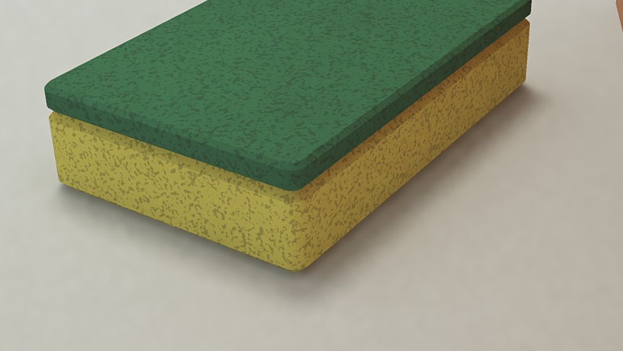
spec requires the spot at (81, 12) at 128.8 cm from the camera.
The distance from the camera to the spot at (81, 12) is 34.2 cm.
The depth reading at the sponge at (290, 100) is 23.4 cm.
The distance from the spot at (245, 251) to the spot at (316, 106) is 3.2 cm.
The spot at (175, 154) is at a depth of 22.9 cm.
